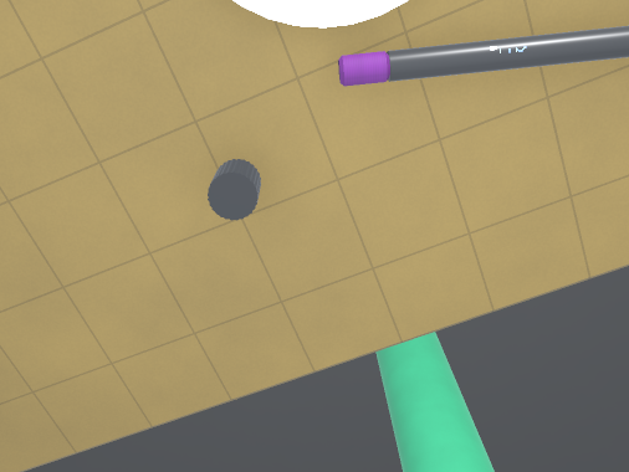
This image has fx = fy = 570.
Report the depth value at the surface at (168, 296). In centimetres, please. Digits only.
19.5

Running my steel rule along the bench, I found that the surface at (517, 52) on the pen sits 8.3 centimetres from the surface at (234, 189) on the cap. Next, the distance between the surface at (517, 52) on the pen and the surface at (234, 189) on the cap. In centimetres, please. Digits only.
8.3

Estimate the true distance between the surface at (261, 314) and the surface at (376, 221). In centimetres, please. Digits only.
4.9

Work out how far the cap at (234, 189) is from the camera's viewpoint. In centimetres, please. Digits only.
15.6

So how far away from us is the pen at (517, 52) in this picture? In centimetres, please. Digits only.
15.2

